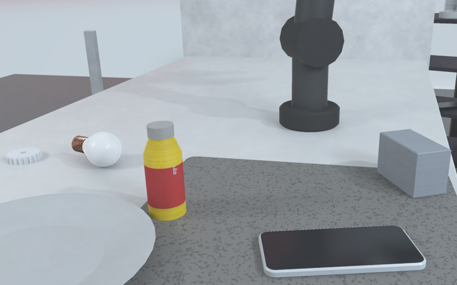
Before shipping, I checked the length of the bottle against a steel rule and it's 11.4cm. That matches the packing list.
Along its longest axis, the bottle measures 11.4cm.
